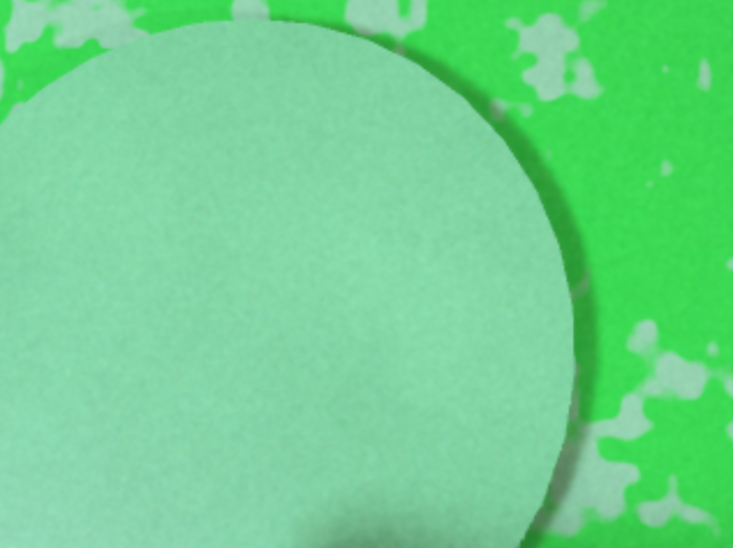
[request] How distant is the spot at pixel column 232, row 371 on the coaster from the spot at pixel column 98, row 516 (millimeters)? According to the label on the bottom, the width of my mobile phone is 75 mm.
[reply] About 28 mm
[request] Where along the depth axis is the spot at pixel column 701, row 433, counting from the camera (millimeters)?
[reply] About 150 mm
